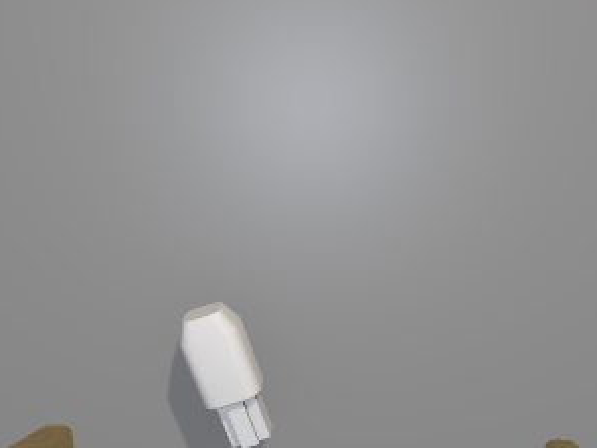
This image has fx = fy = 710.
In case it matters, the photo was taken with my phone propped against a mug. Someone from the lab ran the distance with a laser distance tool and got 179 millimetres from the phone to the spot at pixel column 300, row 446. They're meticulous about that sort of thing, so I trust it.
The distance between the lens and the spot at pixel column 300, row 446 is 179 millimetres.
